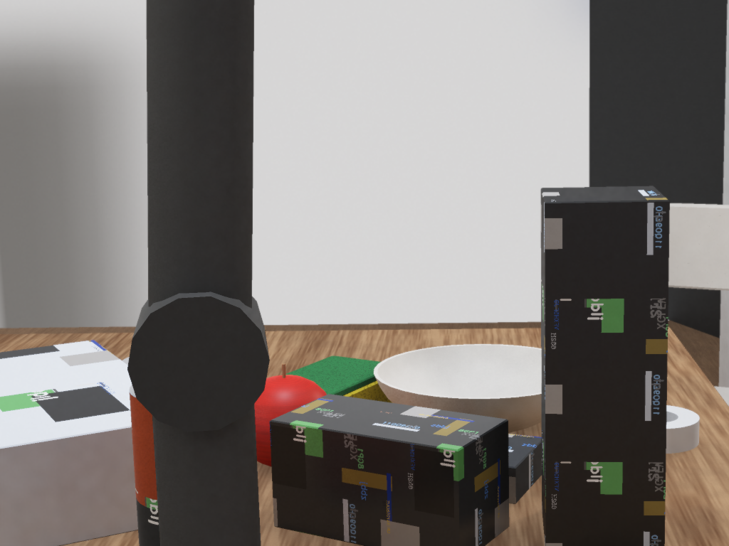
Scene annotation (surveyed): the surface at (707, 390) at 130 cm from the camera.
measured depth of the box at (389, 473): 89.7 cm
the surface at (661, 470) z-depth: 87.7 cm
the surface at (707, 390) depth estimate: 130 cm
